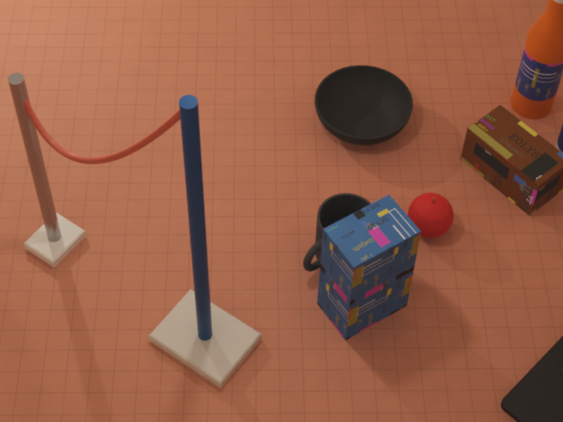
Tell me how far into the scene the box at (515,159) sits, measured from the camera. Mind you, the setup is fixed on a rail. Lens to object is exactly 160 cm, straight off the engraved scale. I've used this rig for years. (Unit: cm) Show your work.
Depth ≈ 160.0 cm (from the question)
No estimate is needed, so the answer is 160.0 cm.
